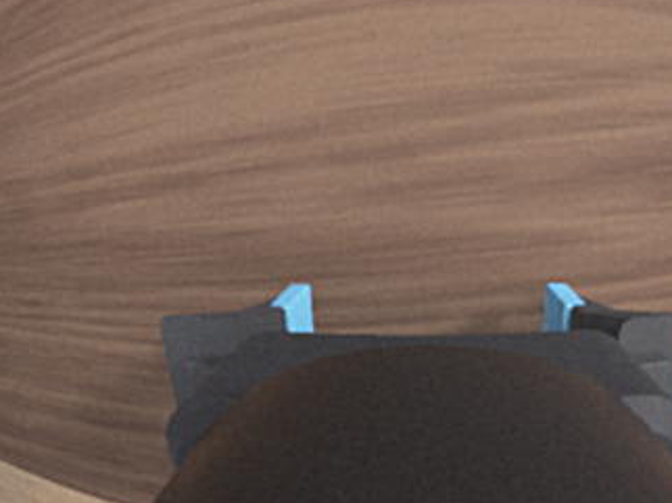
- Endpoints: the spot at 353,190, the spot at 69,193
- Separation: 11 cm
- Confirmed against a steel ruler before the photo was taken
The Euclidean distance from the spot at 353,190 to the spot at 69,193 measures 11 cm.
